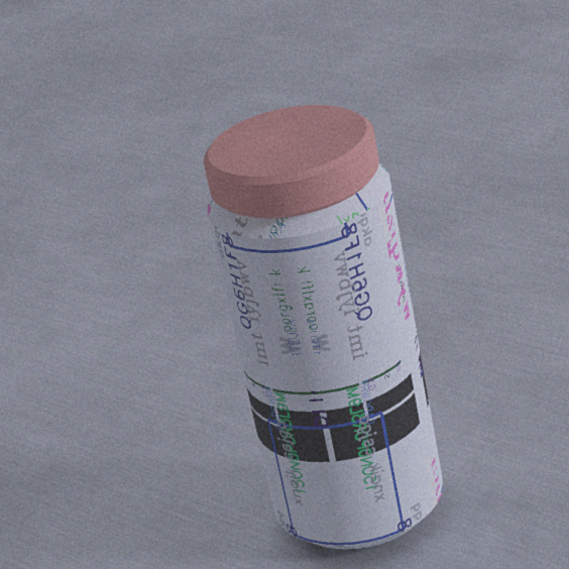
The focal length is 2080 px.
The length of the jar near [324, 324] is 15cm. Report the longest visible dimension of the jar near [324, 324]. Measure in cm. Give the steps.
Physical size = 15.0 cm (your figure)
There's nothing to calculate: the length is 15.0 cm.
